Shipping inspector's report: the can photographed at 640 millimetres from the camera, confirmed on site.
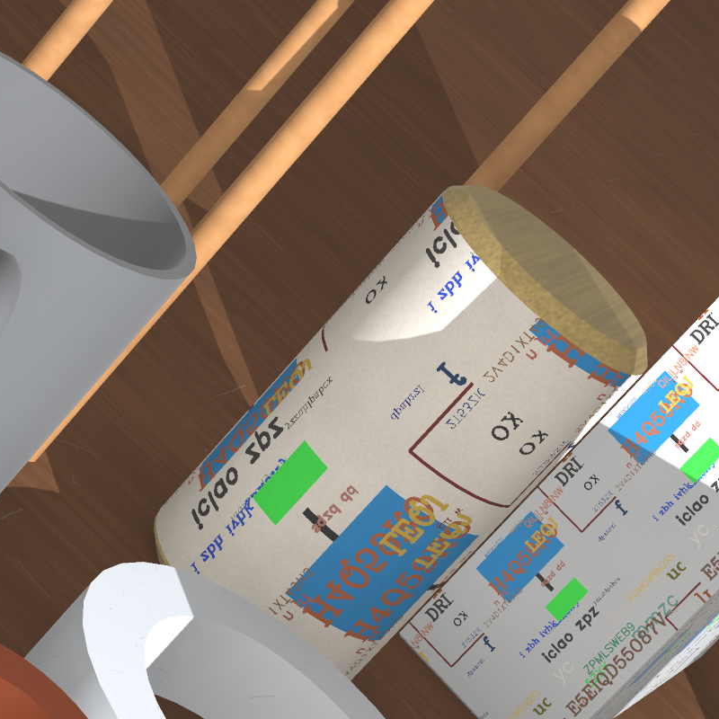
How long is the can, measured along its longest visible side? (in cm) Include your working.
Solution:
Depth = 64.0 cm (as stated)
Edge pixels: (255, 604), (573, 248)
Apparent span = sqrt((573 - 255)^2 + (604 - 248)^2) = 477 px
Focal length ≈ 2590 px
Real span = depth * apparent span / focal length = 64.0 * 477 / 2590 = 11.8 cm
